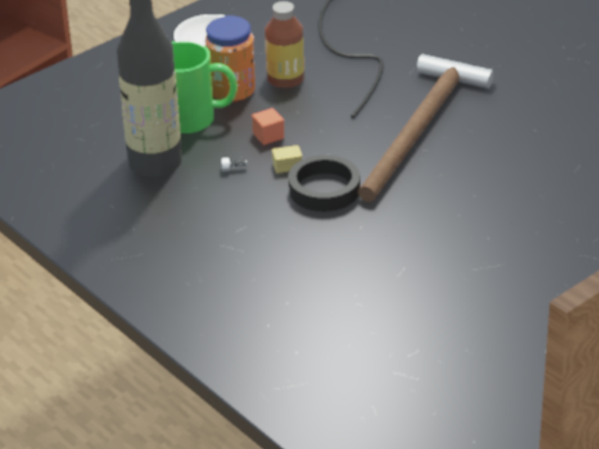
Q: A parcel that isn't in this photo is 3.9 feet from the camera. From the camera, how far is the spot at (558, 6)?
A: 9.5 feet
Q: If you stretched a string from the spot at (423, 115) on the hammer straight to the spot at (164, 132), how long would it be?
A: 1.2 feet
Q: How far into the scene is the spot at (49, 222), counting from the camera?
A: 8.1 feet
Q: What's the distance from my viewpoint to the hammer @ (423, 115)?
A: 8.6 feet
